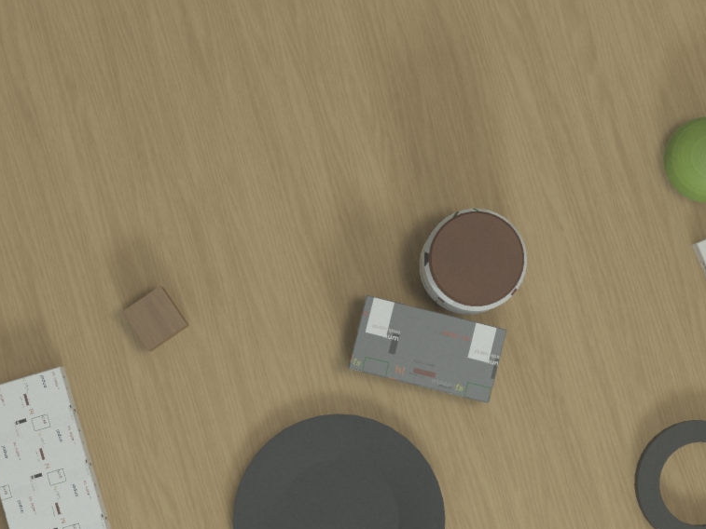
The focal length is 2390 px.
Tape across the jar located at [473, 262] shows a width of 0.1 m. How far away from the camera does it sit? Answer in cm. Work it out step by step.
Physical size = 10.0 cm, as given
Endpoints: (434, 300), (511, 223)
Apparent size = √((511 − 434)² + (300 − 223)²) = 109 px
Distance = focal length × physical size ÷ apparent size = 2390 × 10.0 ÷ 109 = 219.3 cm
